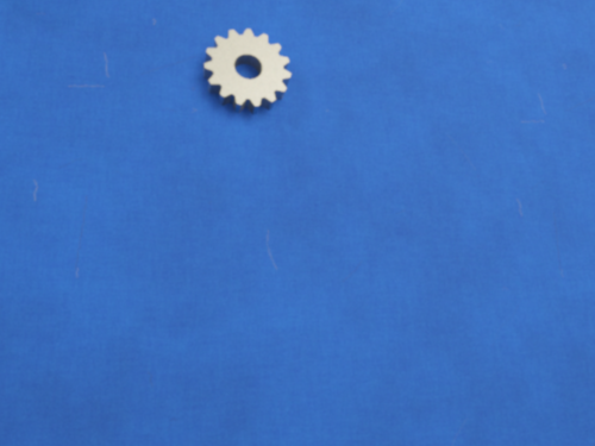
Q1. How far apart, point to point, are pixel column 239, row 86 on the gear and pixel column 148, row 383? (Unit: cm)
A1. It's about 15.9 cm.

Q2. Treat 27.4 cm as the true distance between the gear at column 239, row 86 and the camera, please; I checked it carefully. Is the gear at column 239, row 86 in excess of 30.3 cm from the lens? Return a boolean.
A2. False

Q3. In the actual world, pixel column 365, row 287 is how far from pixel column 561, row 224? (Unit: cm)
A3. 13.5 cm

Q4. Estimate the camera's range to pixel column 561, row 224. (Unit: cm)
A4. 31 cm from the camera.

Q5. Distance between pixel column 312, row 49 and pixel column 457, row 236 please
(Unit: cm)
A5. Straight line: 13.9 cm.

